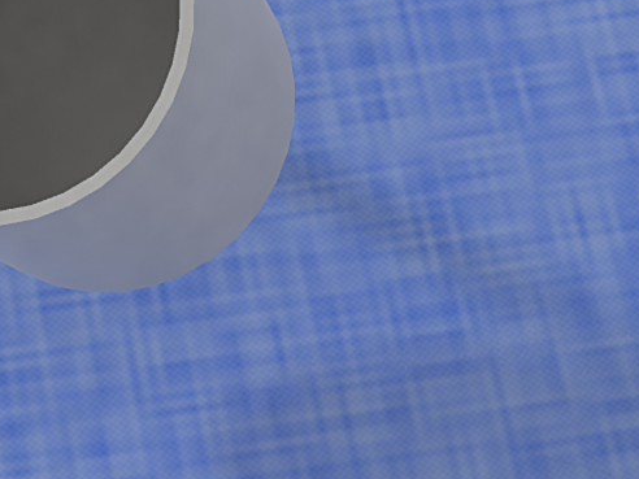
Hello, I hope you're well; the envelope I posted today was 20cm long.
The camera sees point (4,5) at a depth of 96cm.
